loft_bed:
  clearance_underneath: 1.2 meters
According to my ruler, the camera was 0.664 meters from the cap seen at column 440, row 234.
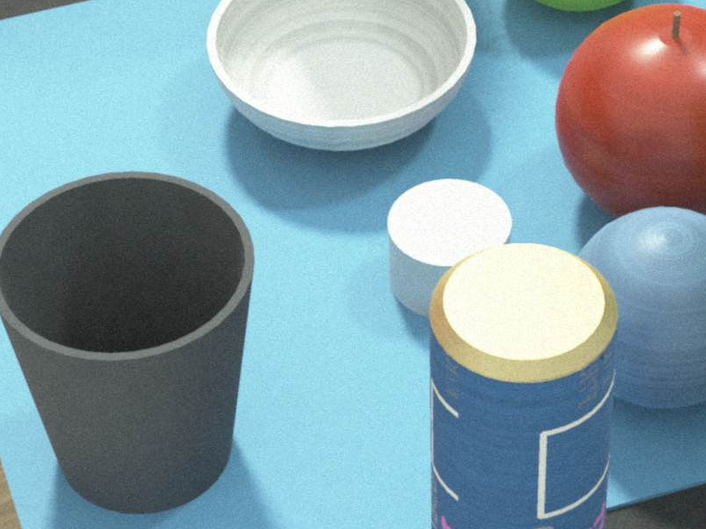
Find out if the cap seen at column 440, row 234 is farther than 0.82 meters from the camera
No.
